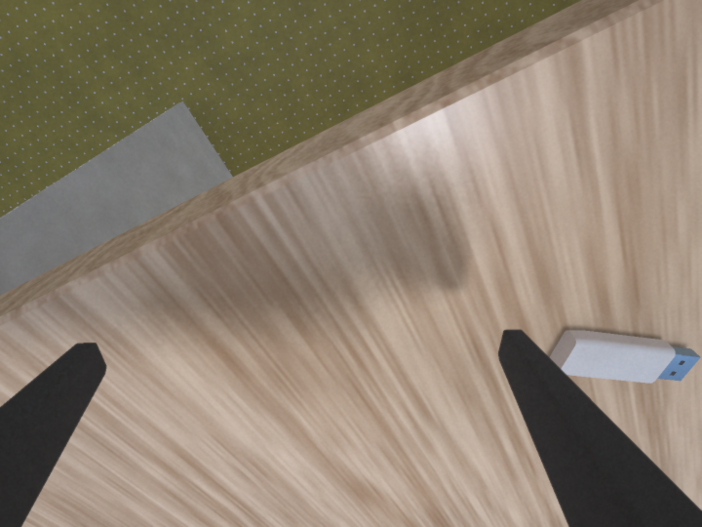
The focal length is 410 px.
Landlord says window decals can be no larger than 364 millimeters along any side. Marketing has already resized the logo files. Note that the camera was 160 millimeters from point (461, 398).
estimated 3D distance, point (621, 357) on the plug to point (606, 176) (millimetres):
67
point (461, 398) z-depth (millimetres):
160
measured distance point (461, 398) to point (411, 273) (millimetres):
64
